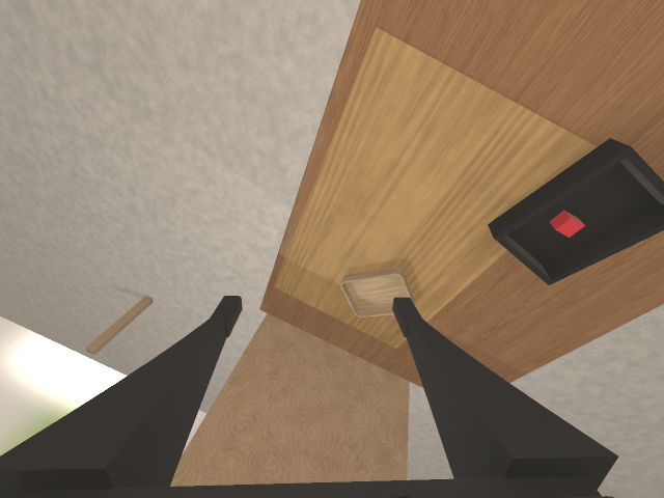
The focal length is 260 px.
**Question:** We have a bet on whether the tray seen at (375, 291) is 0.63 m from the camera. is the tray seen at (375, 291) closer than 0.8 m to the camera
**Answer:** yes

